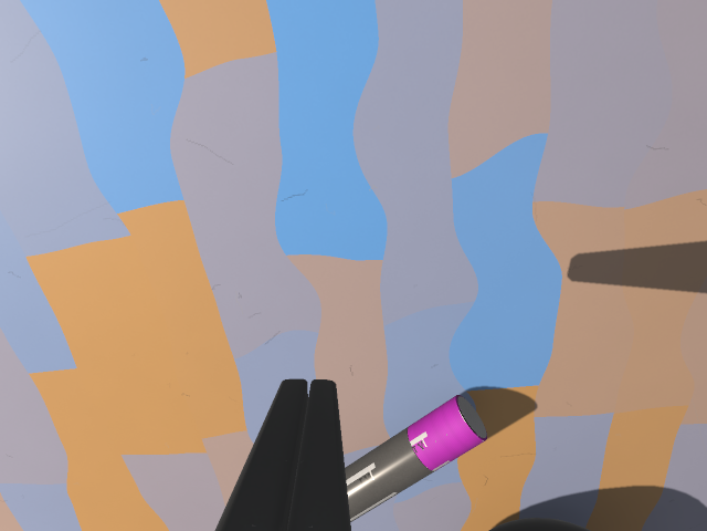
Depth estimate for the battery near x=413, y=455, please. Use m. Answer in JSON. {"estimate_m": 0.186}
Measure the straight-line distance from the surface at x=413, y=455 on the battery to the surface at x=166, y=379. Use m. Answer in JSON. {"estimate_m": 0.094}
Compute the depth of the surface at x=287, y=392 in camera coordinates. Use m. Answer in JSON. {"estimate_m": 0.107}
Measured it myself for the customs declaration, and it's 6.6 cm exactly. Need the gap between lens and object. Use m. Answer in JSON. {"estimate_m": 0.066}
